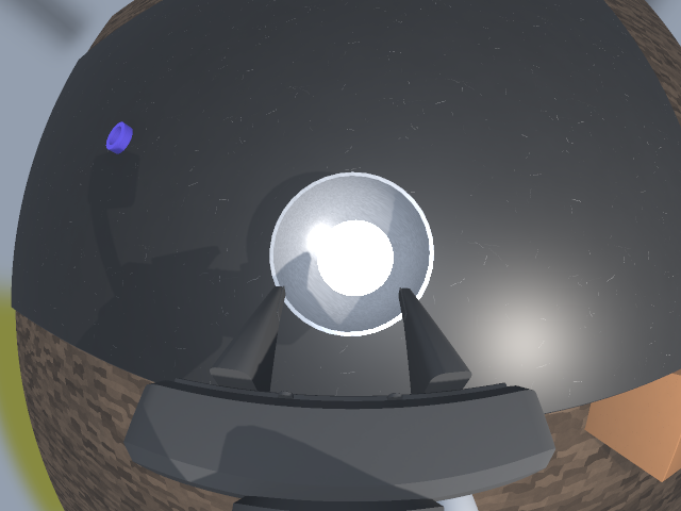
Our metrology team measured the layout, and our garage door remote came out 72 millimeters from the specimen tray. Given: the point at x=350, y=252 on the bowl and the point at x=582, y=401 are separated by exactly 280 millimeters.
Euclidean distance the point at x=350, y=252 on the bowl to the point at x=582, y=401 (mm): 280
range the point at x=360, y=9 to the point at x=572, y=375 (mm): 497
